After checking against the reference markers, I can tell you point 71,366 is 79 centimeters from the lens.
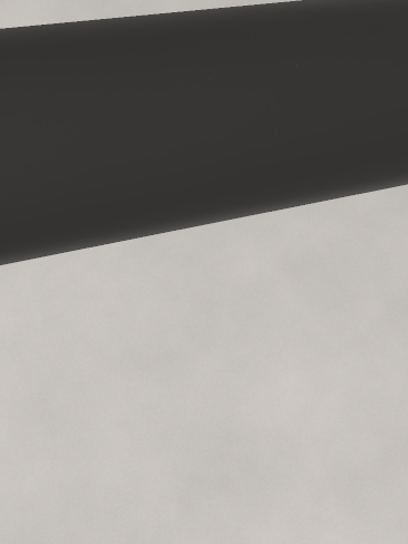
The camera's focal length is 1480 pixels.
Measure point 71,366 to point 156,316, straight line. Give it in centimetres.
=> 5.2 centimeters
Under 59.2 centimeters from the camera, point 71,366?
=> no
